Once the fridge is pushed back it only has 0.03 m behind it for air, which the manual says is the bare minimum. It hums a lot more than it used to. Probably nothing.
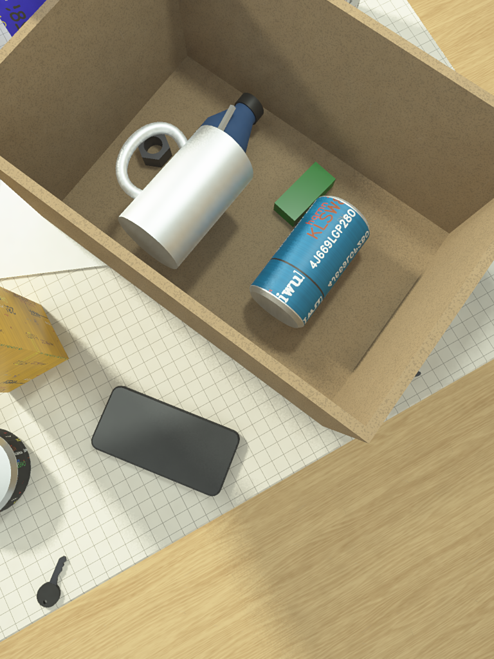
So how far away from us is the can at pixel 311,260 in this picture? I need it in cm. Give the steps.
Real size ≈ 6.3 cm
Edges: (285, 240), (337, 279)
Size in pixels = √((337 − 285)² + (279 − 240)²) = 65 px
Focal length ≈ 440 px
Distance = focal length × real size / size in pixels = 440 × 6.3 / 65 = 42.6 cm
